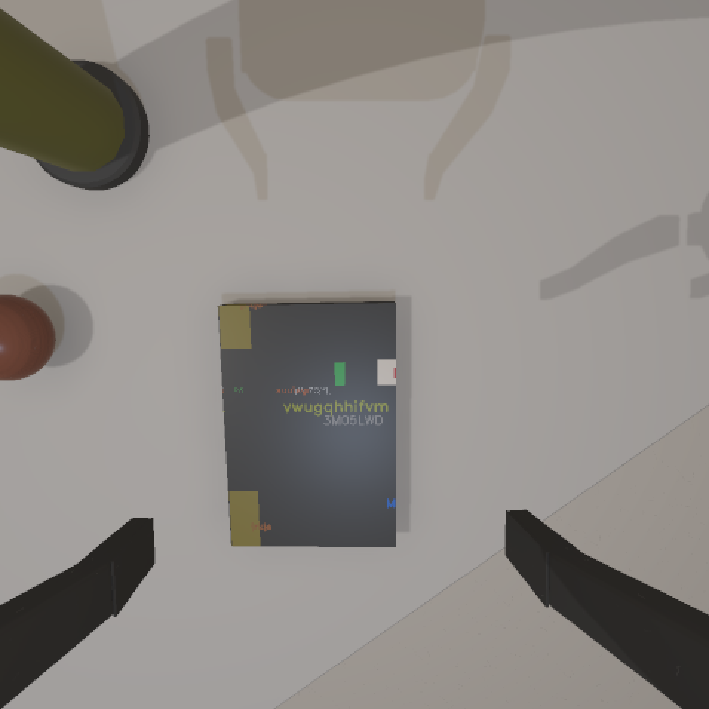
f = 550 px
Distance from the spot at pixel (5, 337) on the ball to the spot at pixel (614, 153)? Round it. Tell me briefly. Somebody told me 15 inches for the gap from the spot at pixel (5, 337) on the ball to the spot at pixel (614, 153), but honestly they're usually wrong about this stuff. About 18 inches, straight-line.
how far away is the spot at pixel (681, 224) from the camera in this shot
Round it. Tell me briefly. Maybe 17 inches.
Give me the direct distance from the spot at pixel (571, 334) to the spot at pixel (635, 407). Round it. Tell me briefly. About 3 inches, straight-line.
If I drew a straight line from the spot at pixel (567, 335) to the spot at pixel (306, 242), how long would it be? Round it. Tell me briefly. Just about 9 inches.
